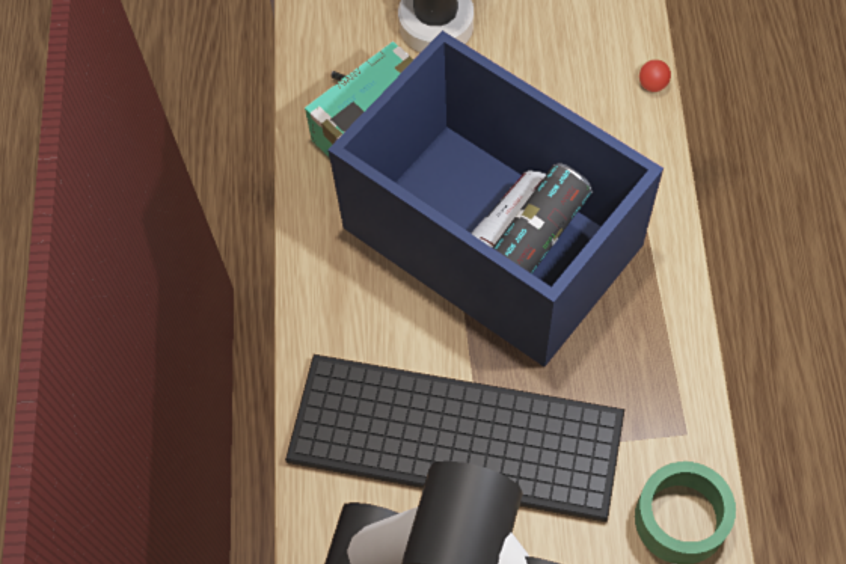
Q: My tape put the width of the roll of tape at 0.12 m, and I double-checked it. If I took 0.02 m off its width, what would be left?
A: 0.1 m
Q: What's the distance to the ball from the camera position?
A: approx. 1.85 m
